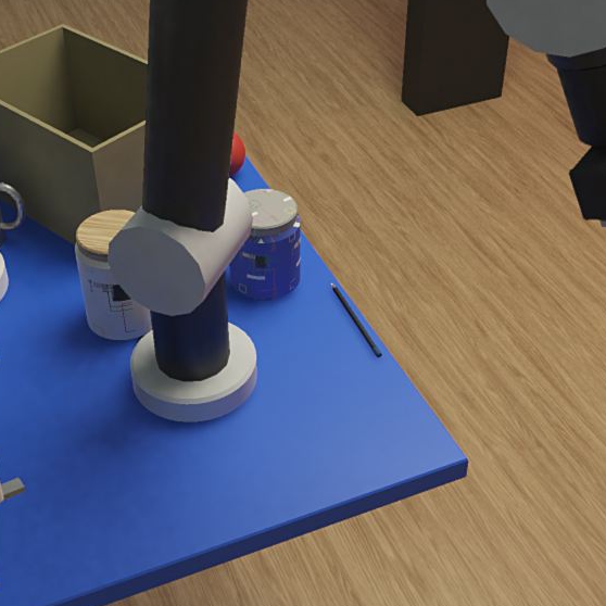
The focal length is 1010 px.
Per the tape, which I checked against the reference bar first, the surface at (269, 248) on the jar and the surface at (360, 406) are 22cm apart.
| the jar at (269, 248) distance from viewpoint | 119.5cm |
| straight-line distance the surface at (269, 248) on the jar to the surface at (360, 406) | 22cm |
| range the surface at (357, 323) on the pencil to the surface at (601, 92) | 53.9cm |
